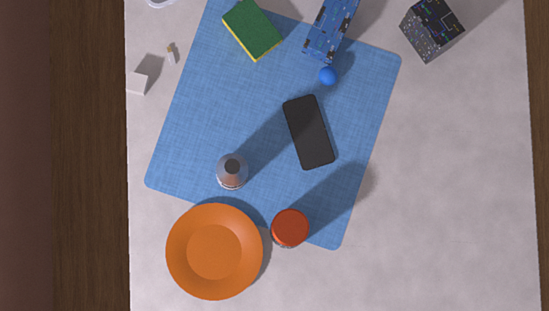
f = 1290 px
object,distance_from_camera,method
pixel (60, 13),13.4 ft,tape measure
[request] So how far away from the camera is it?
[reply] 13.4 ft.
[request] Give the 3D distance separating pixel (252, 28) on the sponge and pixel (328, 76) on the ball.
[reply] 0.7 ft.
